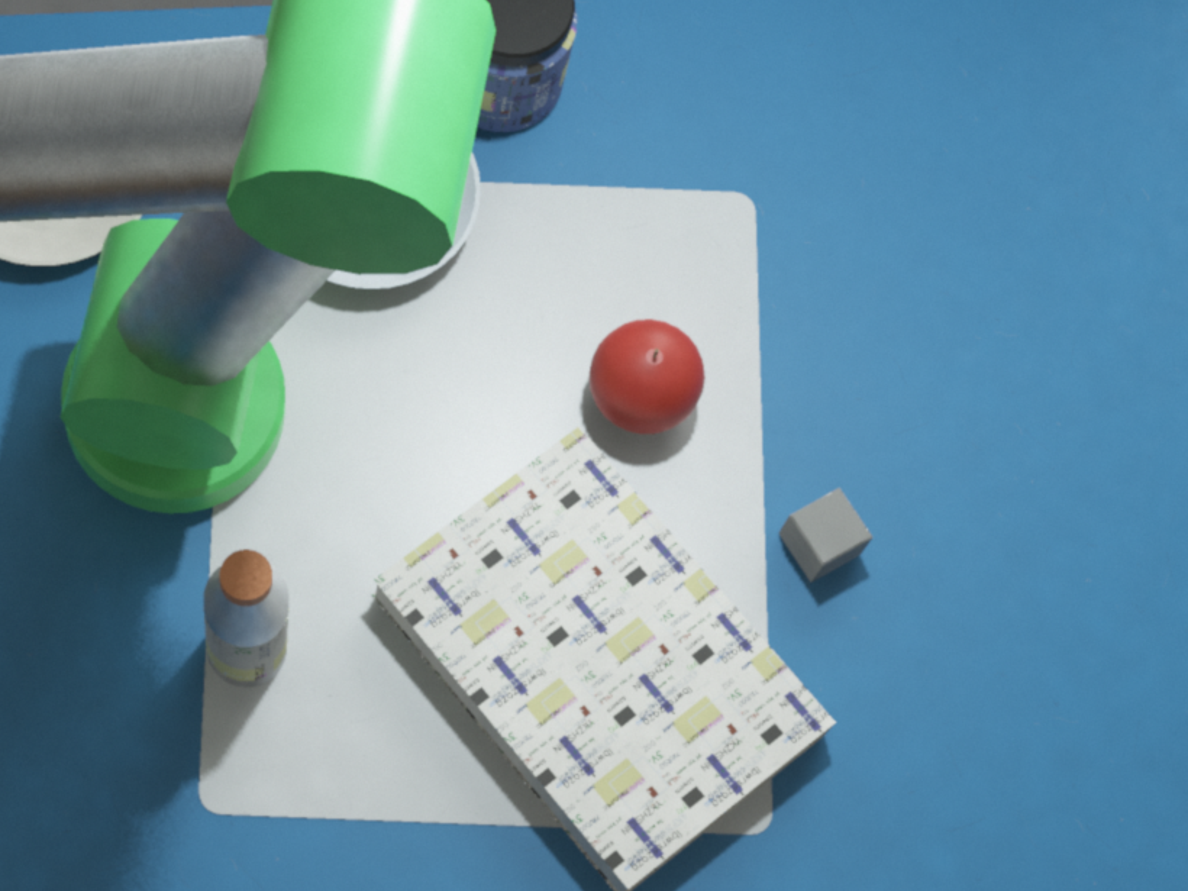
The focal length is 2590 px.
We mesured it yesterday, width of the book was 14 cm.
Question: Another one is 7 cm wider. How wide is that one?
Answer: 21 cm

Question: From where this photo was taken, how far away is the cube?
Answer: Approximately 132 cm

